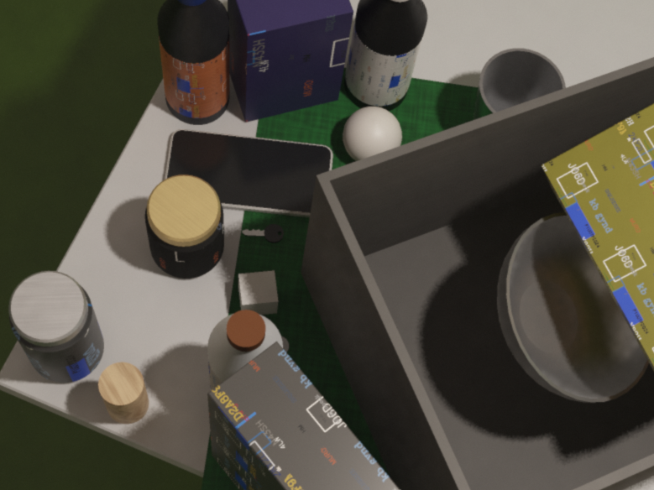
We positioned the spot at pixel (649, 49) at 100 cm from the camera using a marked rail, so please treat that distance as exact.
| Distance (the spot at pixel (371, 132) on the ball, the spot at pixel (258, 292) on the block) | 14.9 cm |
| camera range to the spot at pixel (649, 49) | 100 cm |
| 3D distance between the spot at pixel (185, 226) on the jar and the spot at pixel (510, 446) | 28.3 cm |
